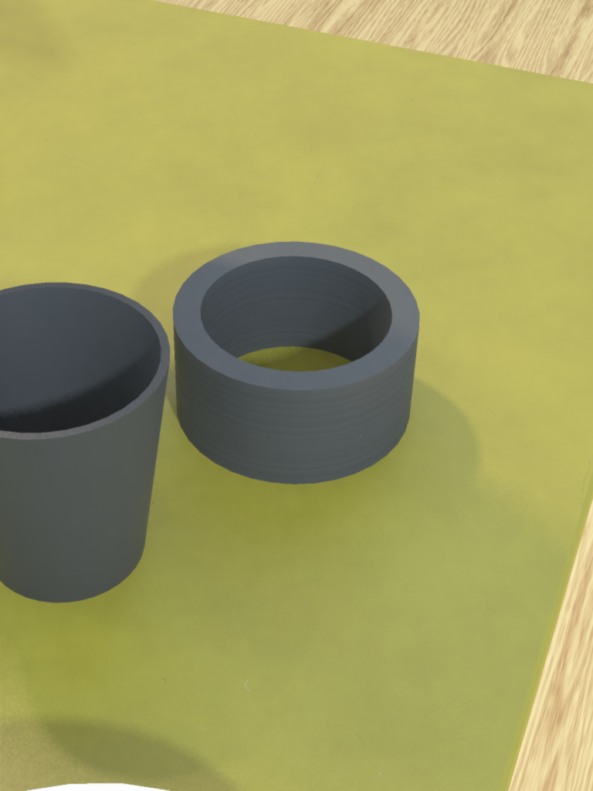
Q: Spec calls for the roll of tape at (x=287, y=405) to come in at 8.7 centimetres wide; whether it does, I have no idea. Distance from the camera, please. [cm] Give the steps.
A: Physical size: about 9.4 cm
Endpoints: (174, 363), (415, 363)
Size in pixels = 415 - 174 = 241 px
Focal length: about 1360 px
Depth = focal length * physical size / size in pixels = 1360 * 9.4 / 241 = 53.0 cm
